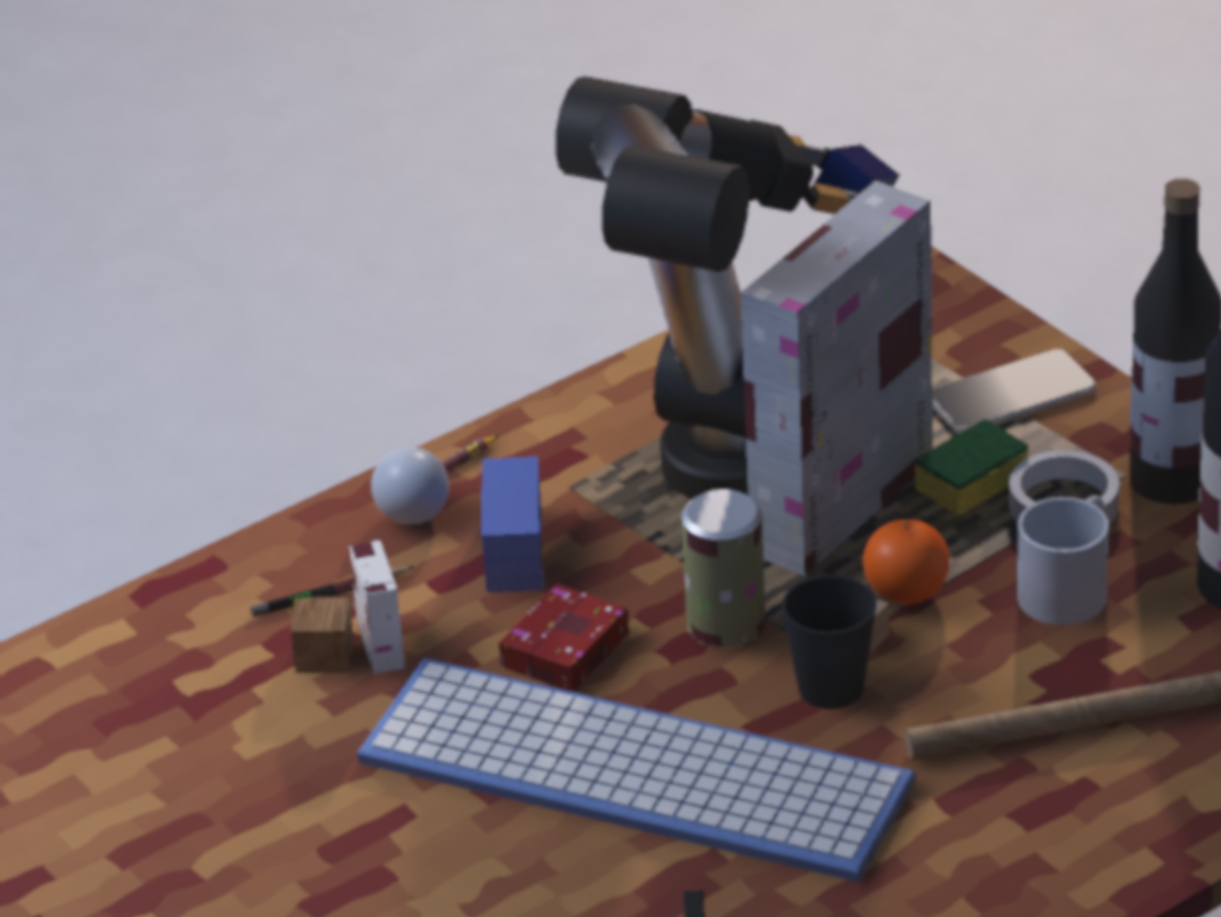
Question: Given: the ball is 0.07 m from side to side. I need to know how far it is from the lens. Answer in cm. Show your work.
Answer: Real size ≈ 7.0 cm (your figure)
Edge pixels: (371, 485), (448, 485)
Apparent size = 448 - 371 = 77 px
Focal length ≈ 4660 px
Distance = focal length × real size / apparent size = 4660 × 7.0 / 77 = 423.6 cm
